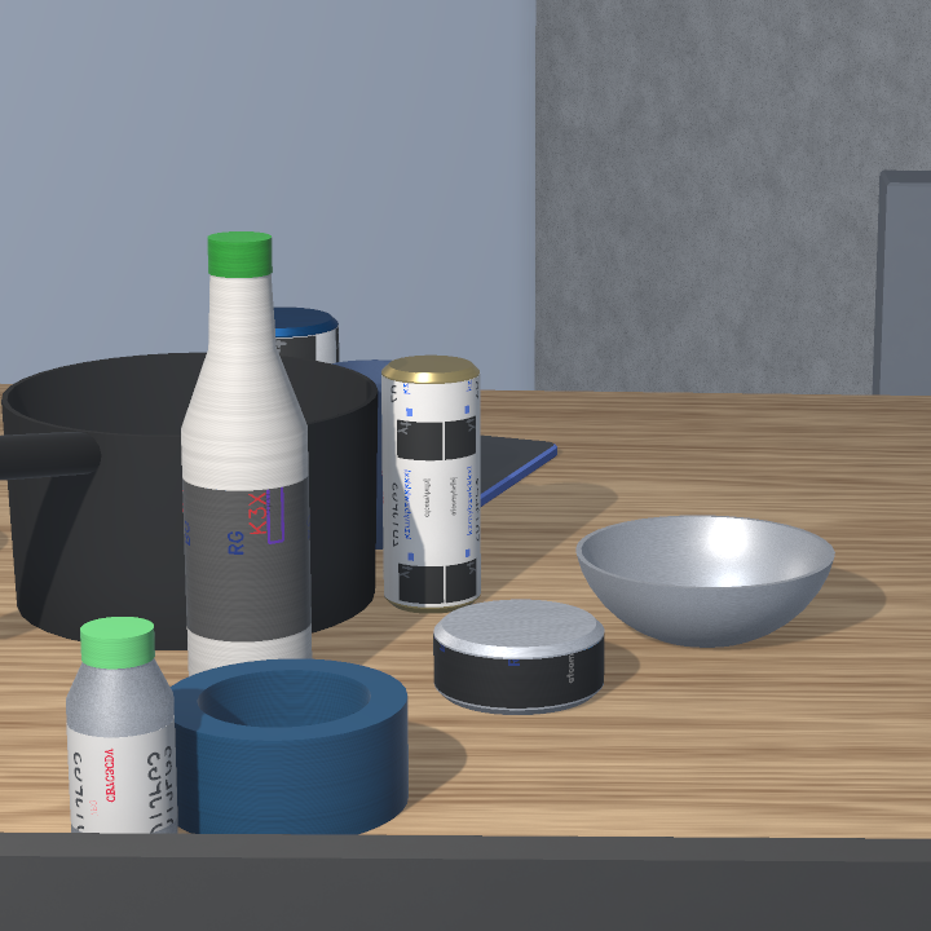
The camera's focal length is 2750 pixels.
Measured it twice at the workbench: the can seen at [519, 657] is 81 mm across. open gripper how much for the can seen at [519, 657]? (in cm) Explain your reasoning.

Real size ~ 8.1 cm (given)
There's nothing to calculate: the width is 8.1 cm.
